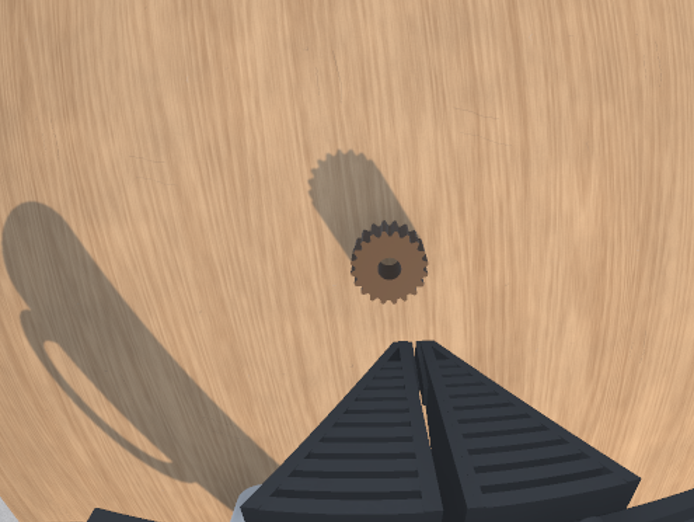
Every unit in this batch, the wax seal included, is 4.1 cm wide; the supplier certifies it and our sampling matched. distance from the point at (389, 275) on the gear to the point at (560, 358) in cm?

10.9 cm.

